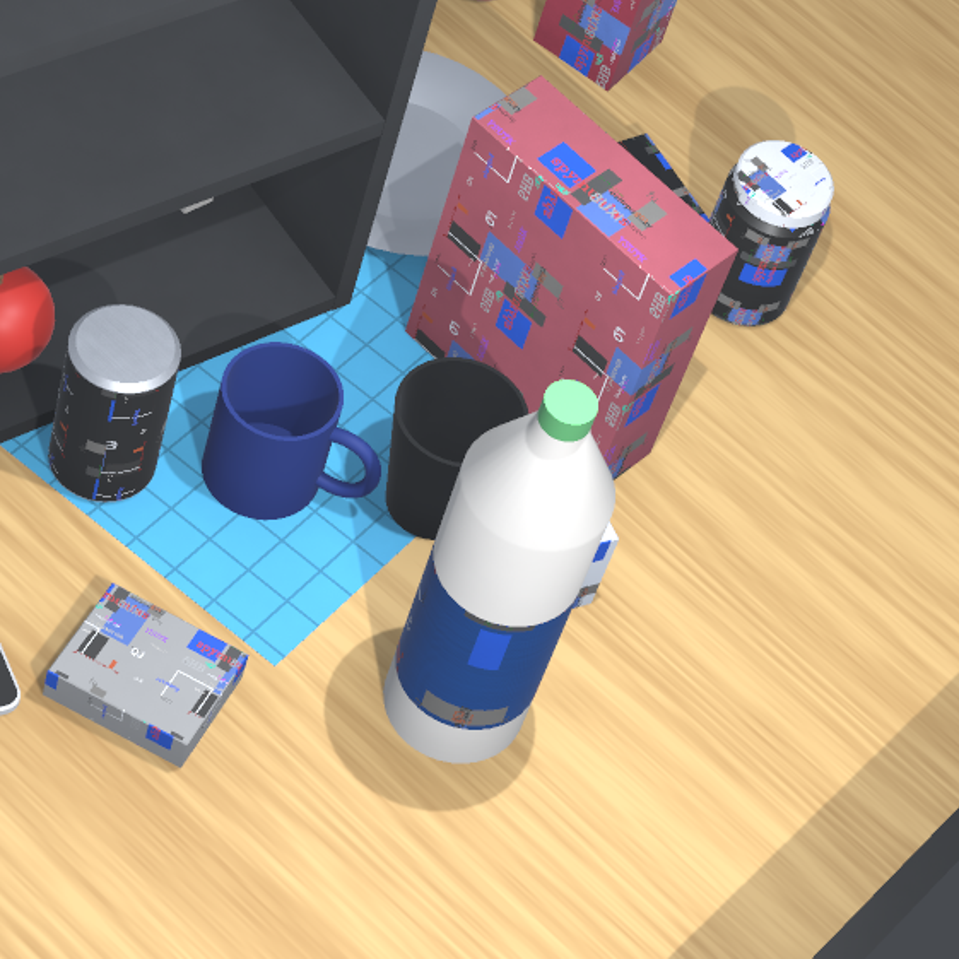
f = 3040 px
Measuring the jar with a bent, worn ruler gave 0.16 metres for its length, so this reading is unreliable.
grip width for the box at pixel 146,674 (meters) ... 0.1
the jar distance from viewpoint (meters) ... 2.04
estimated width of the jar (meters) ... 0.07
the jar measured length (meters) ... 0.14
